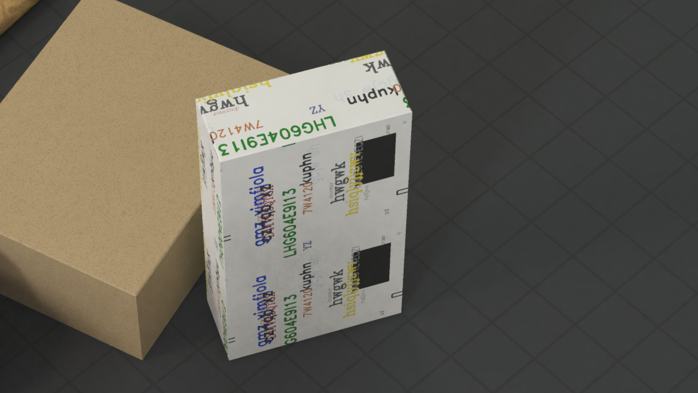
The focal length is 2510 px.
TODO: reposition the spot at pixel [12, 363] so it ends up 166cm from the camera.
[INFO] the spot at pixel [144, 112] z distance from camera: 134cm
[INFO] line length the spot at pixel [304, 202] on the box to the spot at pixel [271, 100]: 6cm
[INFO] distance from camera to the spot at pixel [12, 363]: 132cm
